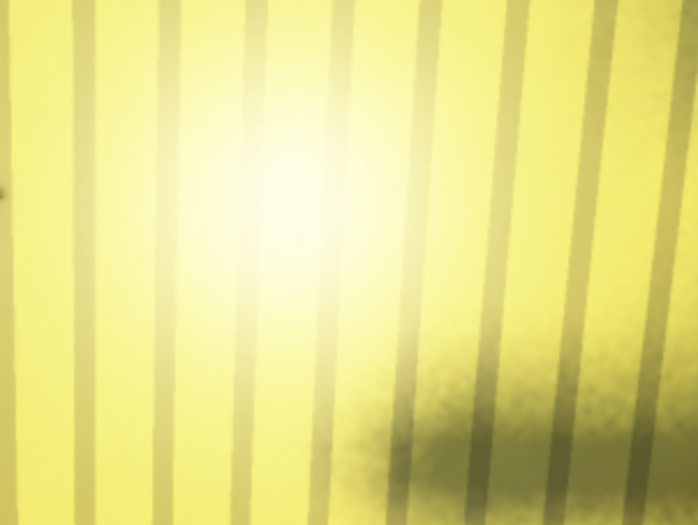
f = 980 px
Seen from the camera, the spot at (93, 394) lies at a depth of 21.5 cm.
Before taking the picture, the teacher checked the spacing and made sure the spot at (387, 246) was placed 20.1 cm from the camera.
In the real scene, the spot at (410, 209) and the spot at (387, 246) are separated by 0.9 cm, point to point.
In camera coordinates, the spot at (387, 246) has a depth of 20.1 cm.
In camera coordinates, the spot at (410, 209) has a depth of 19.9 cm.
